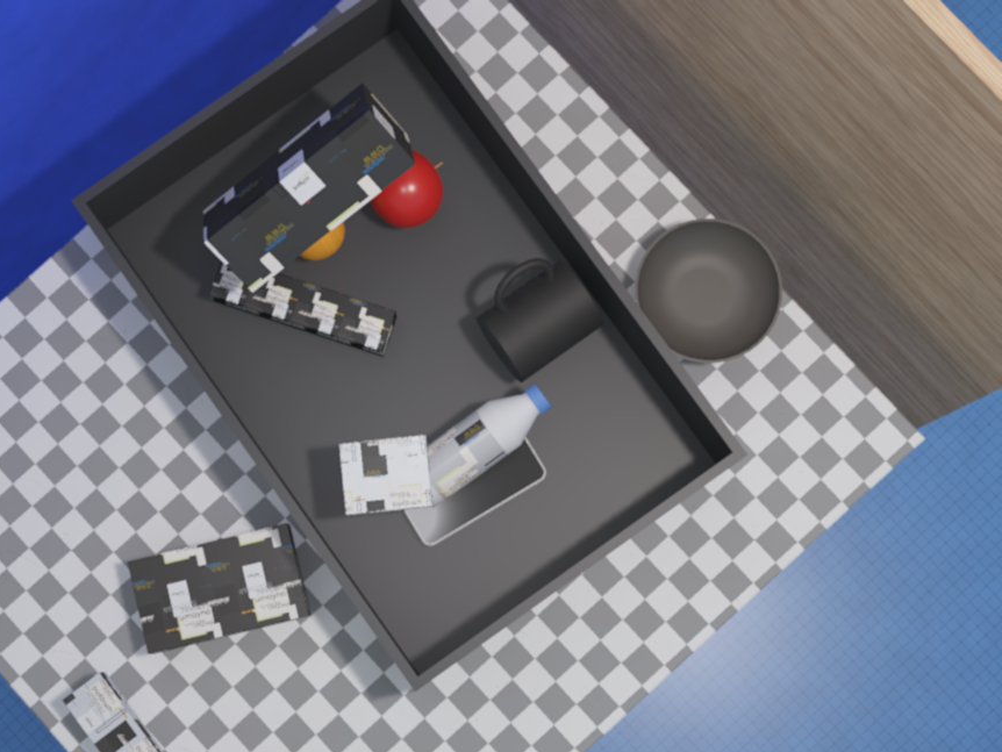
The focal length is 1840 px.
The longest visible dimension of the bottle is 0.5 feet.
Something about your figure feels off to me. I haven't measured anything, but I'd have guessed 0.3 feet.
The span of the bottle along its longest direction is 0.5 feet.
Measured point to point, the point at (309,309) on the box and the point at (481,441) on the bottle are 0.8 feet apart.
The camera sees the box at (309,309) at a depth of 6.3 feet.
